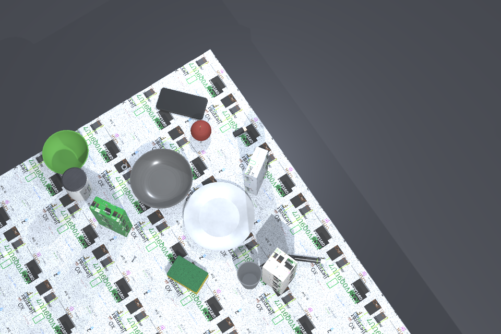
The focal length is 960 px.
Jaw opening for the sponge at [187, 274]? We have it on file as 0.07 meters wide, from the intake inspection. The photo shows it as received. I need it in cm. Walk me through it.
Actual span = 7.0 cm (given)
Answer: 7.0 cm
